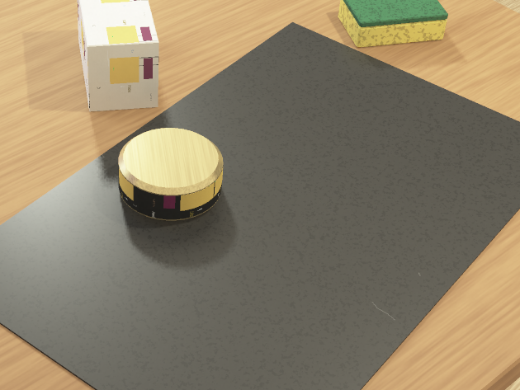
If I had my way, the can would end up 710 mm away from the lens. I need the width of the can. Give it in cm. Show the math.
Distance ≈ 85.9 cm
Edges: (118, 174), (222, 174)
Size in pixels = 222 - 118 = 104 px
Focal length ≈ 1080 px
Real size = distance * size in pixels / focal length = 85.9 * 104 / 1080 = 8.3 cm
